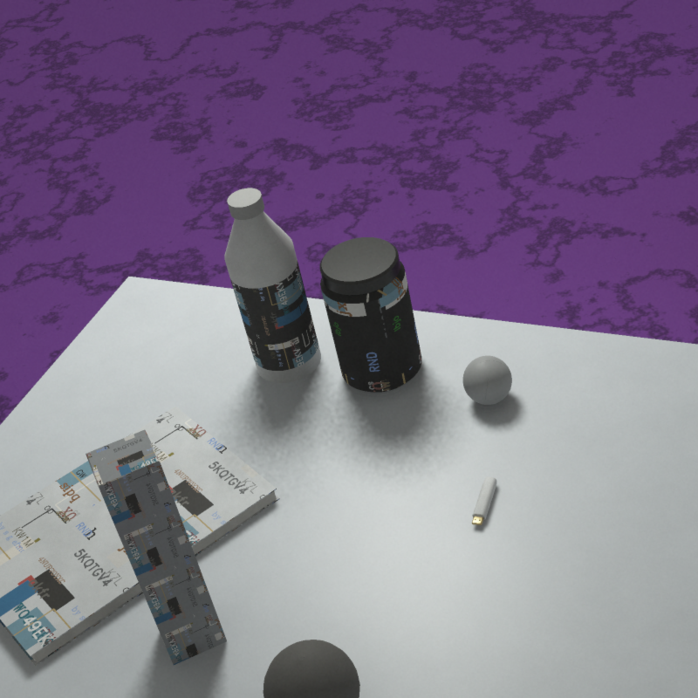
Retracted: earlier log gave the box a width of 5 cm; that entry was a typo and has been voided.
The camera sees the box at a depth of 93 cm.
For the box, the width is 4 cm.
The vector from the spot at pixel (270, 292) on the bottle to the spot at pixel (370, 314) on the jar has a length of 10 cm.
